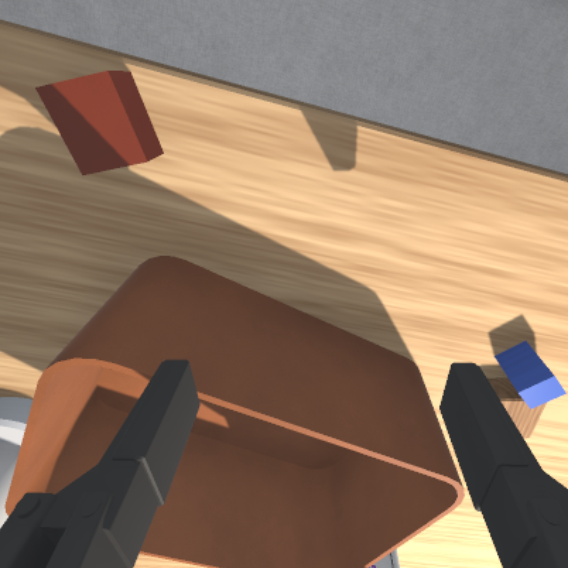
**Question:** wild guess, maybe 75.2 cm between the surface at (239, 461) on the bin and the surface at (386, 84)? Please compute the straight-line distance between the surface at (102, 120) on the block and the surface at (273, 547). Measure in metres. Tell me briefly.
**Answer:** approx 0.283 m

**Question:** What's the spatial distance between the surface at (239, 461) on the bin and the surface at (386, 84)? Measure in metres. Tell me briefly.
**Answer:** roughly 0.855 m

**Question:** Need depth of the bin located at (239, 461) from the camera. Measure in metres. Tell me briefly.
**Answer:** About 0.284 m from the camera.

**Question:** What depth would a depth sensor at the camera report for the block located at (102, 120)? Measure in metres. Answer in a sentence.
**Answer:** It's about 0.138 m away.

